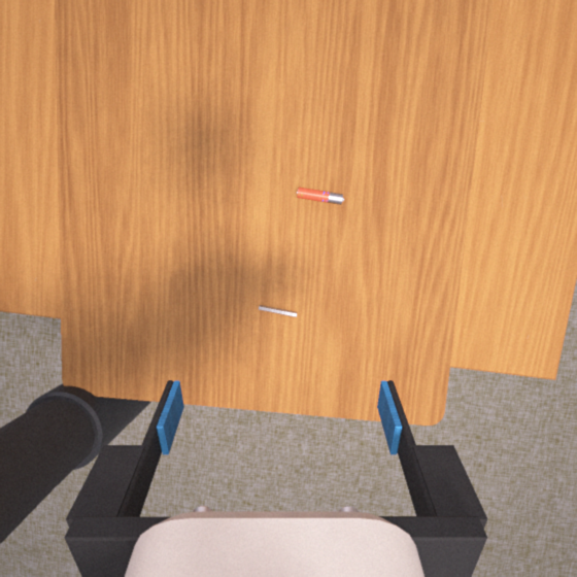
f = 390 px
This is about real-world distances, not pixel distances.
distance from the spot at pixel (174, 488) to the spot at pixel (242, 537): 122.7 centimeters
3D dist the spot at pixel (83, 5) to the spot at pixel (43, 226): 21.9 centimeters
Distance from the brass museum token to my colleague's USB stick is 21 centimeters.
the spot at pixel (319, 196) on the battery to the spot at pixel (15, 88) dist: 32.7 centimeters
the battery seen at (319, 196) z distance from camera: 37.2 centimeters
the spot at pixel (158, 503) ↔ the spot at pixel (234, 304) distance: 102.1 centimeters
